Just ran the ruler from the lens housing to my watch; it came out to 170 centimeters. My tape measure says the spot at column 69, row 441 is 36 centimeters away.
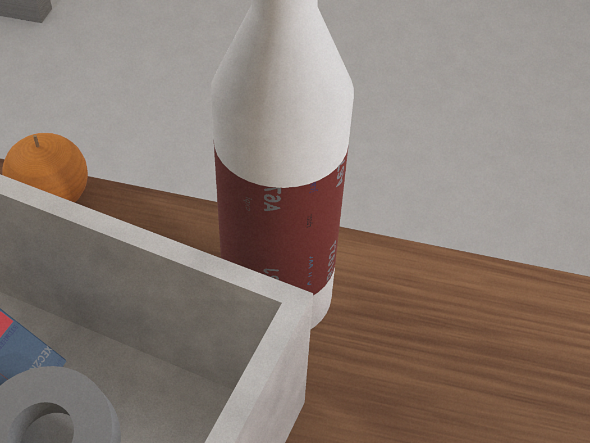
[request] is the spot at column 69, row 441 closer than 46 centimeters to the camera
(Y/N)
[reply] Y.
